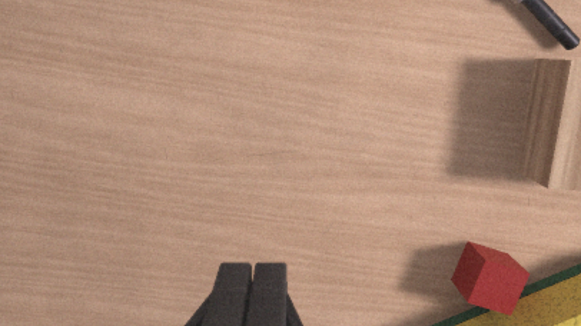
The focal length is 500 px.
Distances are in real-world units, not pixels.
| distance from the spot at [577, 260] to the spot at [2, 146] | 26 cm |
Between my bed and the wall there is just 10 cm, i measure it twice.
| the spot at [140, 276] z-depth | 23 cm |
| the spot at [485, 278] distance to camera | 21 cm |
